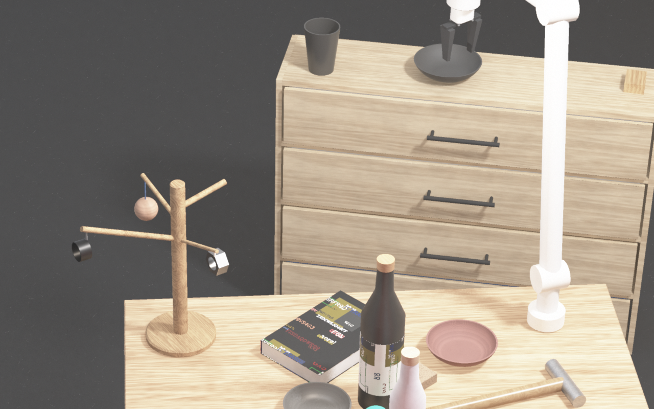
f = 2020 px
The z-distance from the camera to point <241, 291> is 16.9 feet.
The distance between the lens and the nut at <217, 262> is 11.3 feet.
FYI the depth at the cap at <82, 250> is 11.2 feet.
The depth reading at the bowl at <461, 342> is 12 feet.
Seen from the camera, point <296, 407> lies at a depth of 11.5 feet.
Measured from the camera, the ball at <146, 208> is 11.8 feet away.
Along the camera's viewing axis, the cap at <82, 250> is 11.2 feet out.
